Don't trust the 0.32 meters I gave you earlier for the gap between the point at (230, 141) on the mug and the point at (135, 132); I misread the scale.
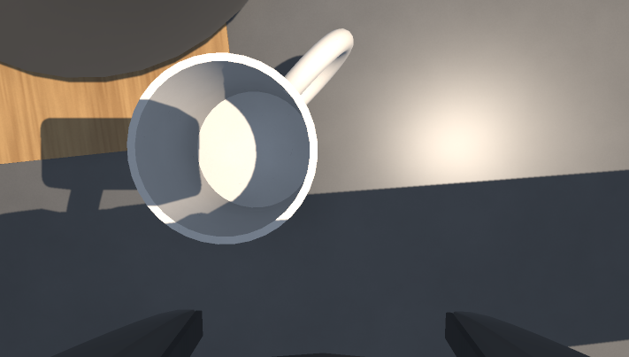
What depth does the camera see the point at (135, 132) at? 0.141 meters
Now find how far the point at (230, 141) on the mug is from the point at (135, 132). 0.075 meters
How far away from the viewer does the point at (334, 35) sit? 0.151 meters
